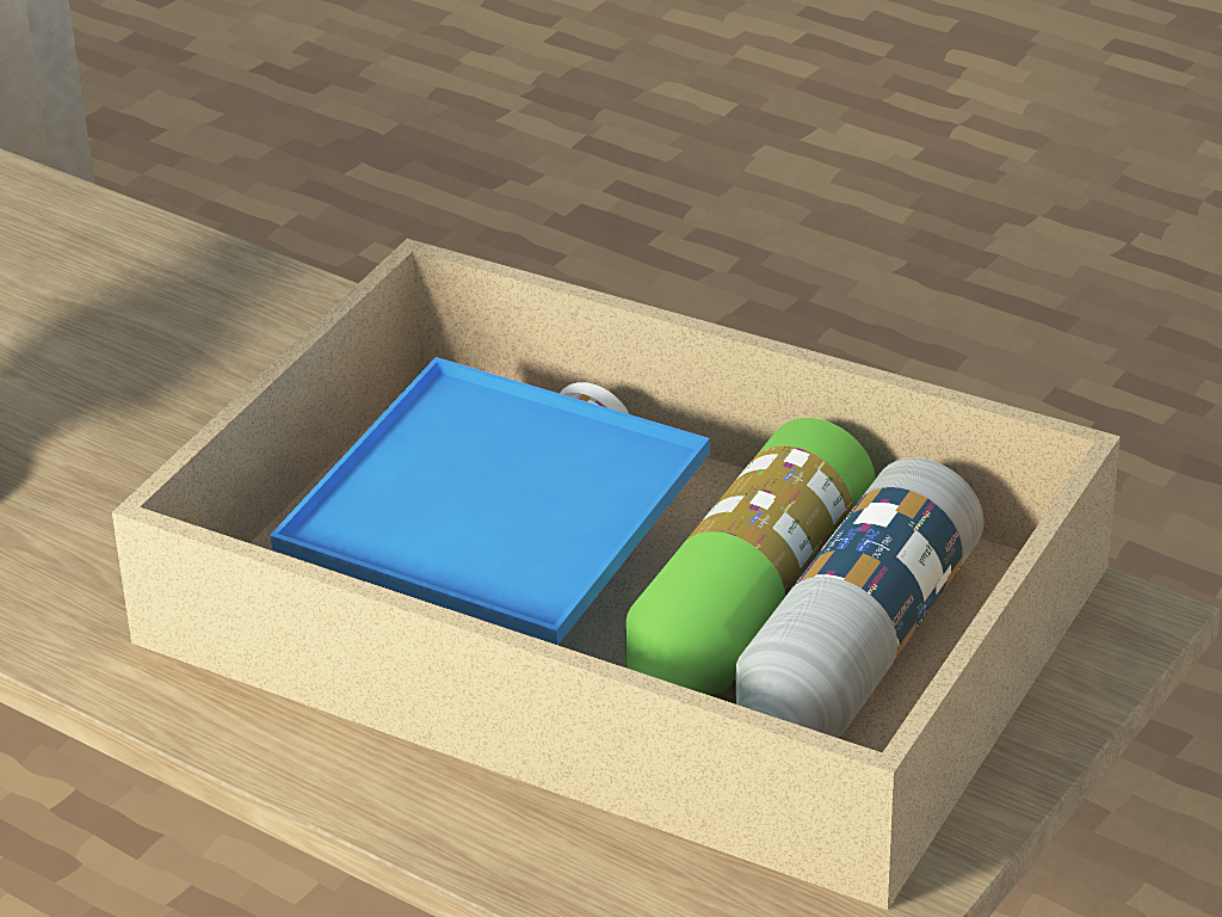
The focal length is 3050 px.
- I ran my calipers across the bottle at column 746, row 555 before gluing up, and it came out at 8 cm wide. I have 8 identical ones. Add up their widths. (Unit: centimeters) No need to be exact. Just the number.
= 64
